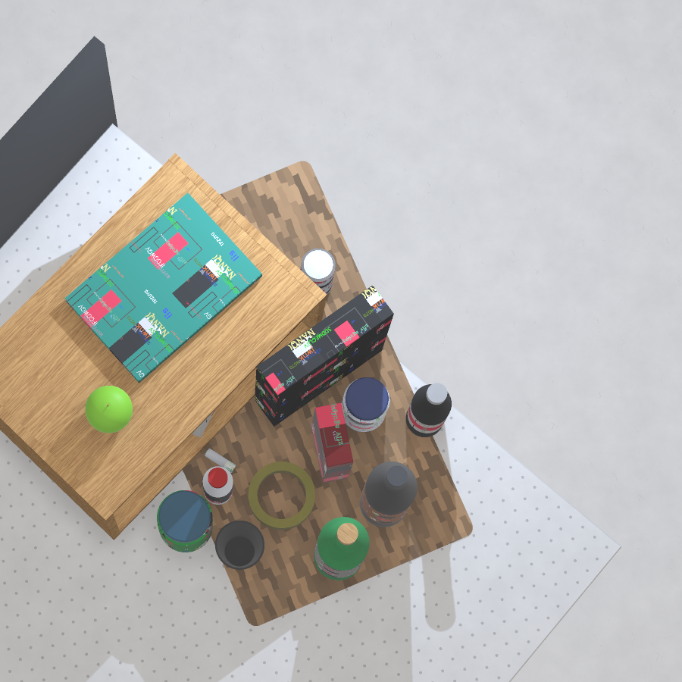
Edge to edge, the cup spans 7 centimetres.
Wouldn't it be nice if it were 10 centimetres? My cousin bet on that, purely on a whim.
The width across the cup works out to 7 centimetres.
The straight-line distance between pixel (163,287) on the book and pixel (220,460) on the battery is 35 centimetres.
